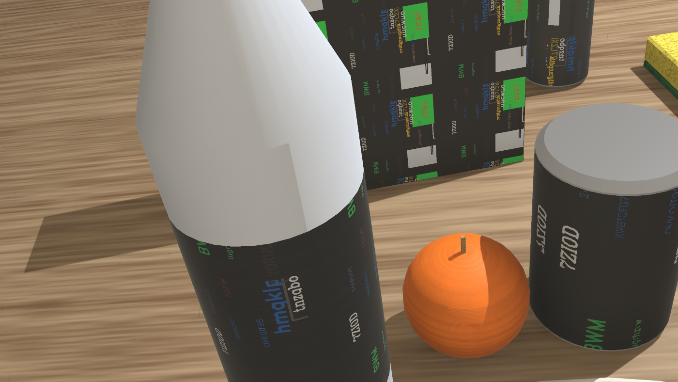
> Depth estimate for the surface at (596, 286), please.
About 32.7 centimetres
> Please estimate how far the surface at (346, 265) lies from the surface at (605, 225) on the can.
About 12.9 centimetres
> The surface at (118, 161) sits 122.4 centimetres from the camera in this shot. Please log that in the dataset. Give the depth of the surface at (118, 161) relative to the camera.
122.4 centimetres
